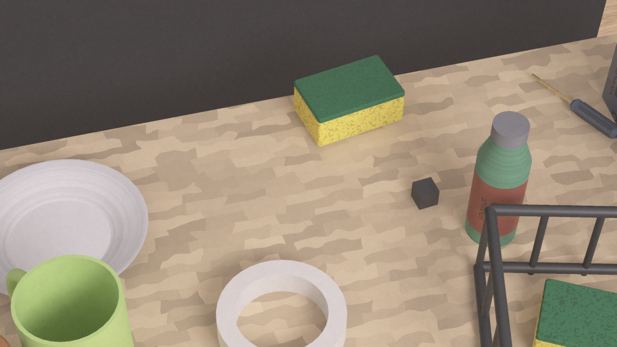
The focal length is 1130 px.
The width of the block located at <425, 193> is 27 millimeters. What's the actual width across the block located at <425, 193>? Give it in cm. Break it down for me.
True span = 2.7 cm (given)
No estimate is needed, so the answer is 2.7 cm.
